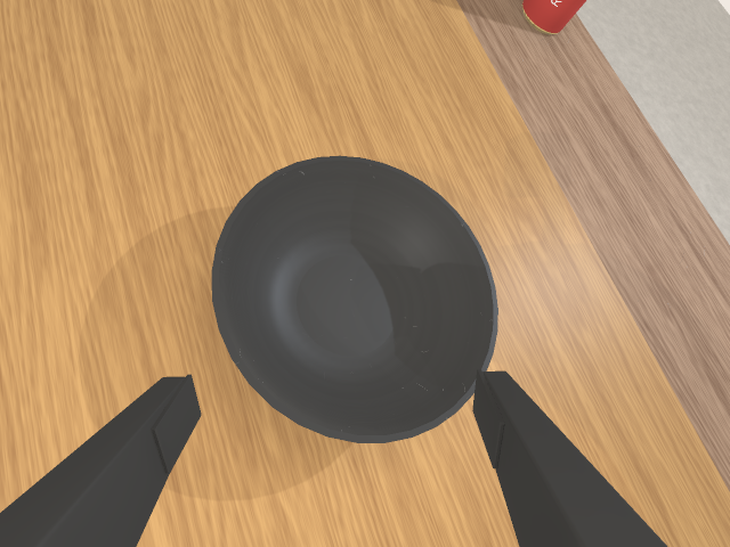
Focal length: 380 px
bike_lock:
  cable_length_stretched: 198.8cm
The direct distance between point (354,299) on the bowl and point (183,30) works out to 21.5cm.
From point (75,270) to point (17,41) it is 14.5cm.
